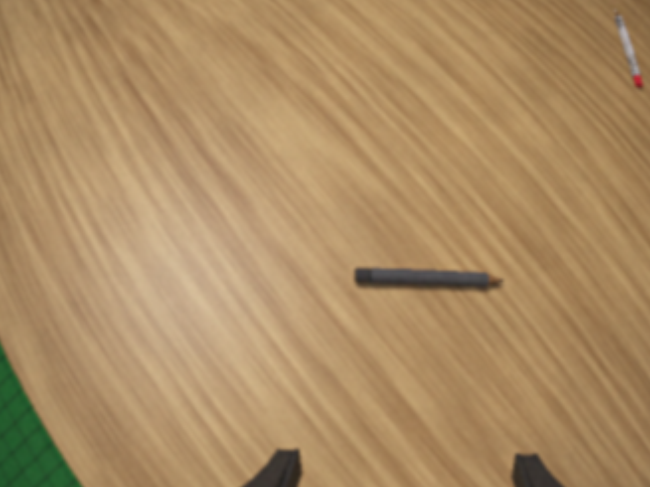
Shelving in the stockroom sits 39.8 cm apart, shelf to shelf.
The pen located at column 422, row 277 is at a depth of 26 cm.
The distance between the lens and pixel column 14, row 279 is 25.2 cm.
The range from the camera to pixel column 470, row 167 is 30.5 cm.
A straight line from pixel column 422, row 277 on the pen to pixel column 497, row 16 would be 27.8 cm long.
